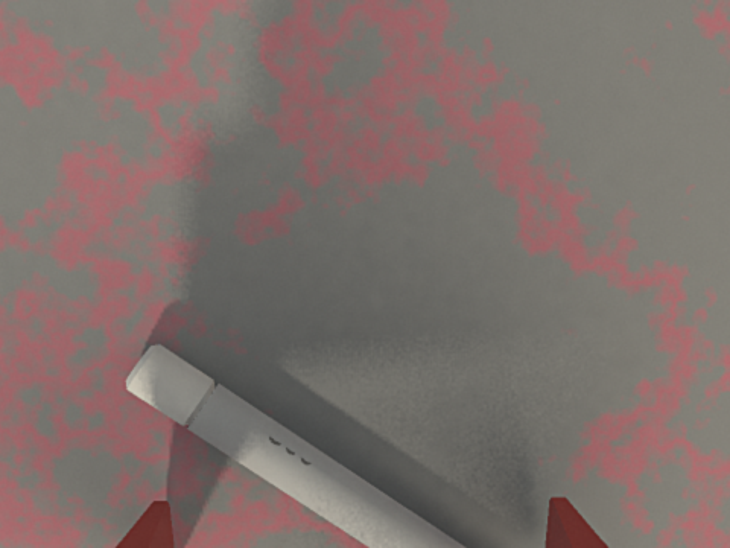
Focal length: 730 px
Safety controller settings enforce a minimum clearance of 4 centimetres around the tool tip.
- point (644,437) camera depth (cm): 14.5
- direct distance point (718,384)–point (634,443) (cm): 2.1
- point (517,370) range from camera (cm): 14.2
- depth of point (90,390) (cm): 13.5
